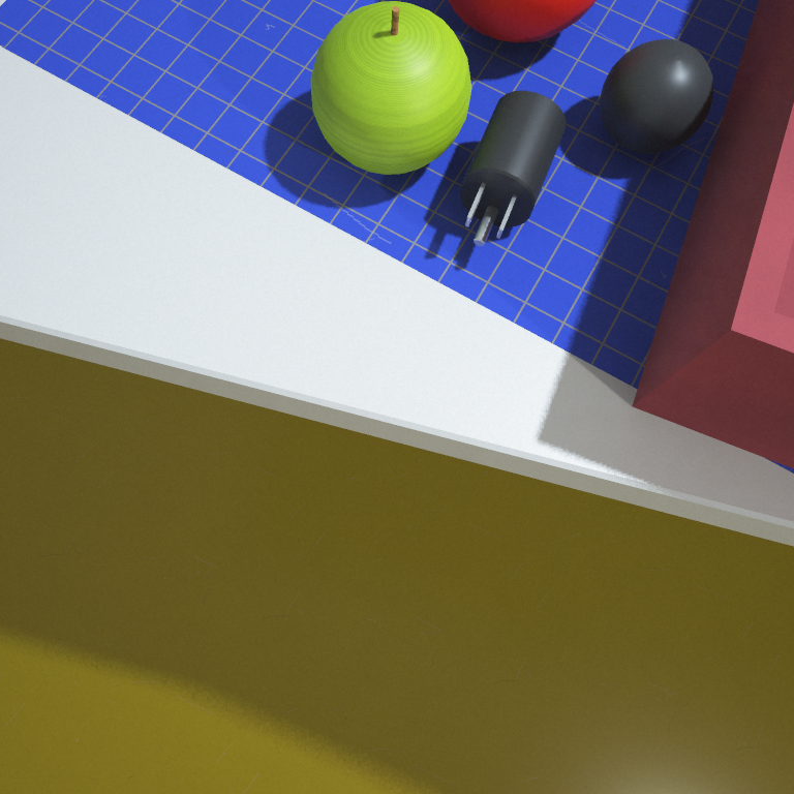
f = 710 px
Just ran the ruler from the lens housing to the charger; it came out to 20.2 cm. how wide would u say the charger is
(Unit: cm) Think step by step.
Distance from the camera ≈ 20.2 cm (from the question)
Opposite edges: (474, 155), (543, 183)
Apparent span = √((543 − 474)² + (183 − 155)²) = 74 px
Physical span = distance from the camera × apparent span ÷ focal length = 20.2 × 74 ÷ 710 = 2.1 cm
